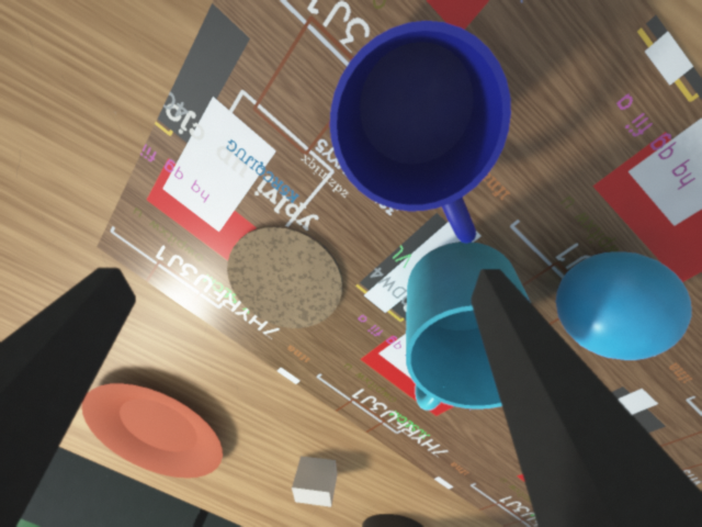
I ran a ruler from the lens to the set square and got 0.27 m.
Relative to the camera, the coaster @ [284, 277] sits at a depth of 0.28 m.
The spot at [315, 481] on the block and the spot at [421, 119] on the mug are 0.39 m apart.
